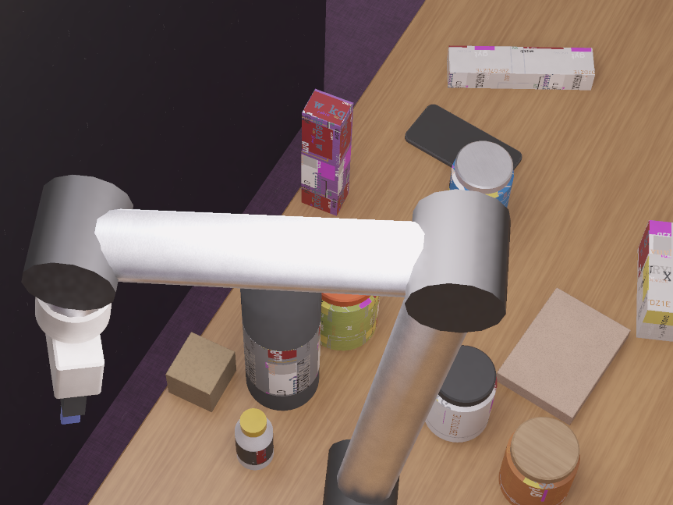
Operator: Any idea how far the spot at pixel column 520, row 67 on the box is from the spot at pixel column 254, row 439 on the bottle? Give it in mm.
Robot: 652
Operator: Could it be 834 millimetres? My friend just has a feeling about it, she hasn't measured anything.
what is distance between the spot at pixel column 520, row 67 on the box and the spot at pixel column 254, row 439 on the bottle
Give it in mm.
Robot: 652
